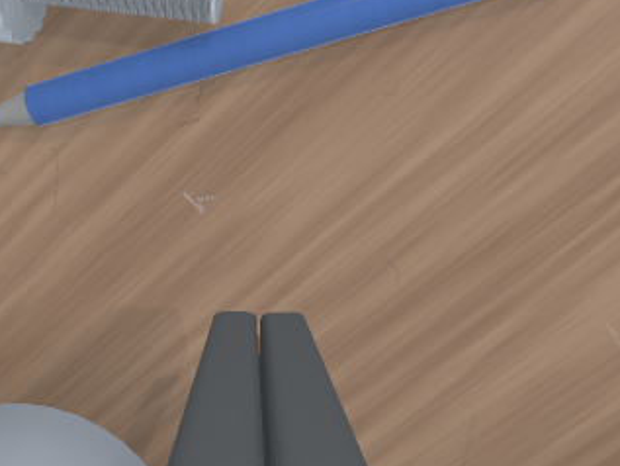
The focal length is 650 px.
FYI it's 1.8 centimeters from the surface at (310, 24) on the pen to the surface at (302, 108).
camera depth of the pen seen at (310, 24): 11.3 centimeters
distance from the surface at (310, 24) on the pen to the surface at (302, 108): 1.8 centimeters
